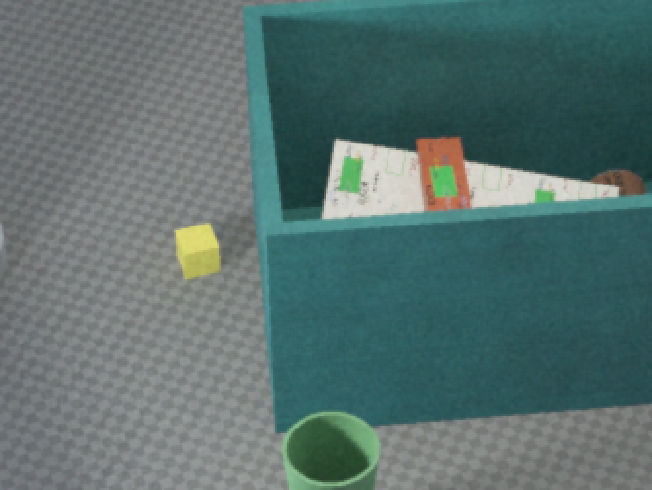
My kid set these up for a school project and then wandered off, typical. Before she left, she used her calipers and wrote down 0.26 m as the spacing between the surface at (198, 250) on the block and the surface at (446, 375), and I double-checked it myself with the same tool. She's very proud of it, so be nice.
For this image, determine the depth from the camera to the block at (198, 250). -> About 2.16 m
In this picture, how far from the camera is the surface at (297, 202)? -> About 2.23 m
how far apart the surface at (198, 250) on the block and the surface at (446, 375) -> 0.26 m
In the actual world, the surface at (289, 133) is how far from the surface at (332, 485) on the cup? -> About 0.4 m
